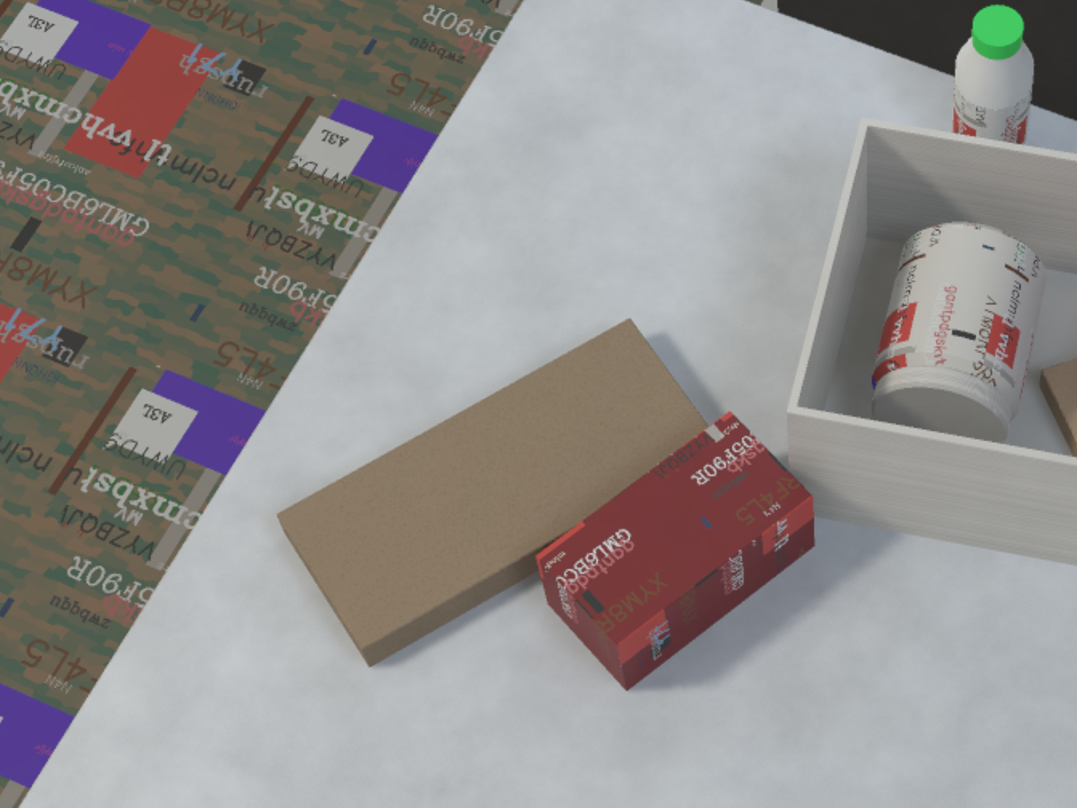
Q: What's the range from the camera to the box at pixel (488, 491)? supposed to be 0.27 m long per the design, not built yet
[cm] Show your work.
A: Real size ≈ 24.2 cm
Opposite edges: (323, 590), (680, 386)
Apparent size = √((680 - 323)² + (590 - 386)²) = 411 px
Focal length ≈ 2600 px
Depth = focal length × real size / apparent size = 2600 × 24.2 / 411 = 153.1 cm
